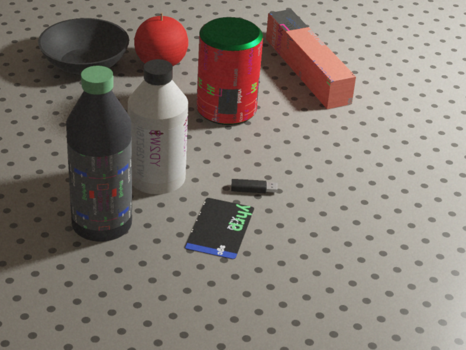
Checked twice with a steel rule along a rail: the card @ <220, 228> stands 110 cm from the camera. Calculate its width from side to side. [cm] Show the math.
Distance ≈ 110.0 cm (your figure)
Edges: (196, 219), (243, 236)
Size in pixels = √((243 − 196)² + (236 − 219)²) = 50 px
Focal length ≈ 1000 px
Real size = distance × size in pixels ÷ focal length = 110.0 × 50 ÷ 1000 = 5.5 cm
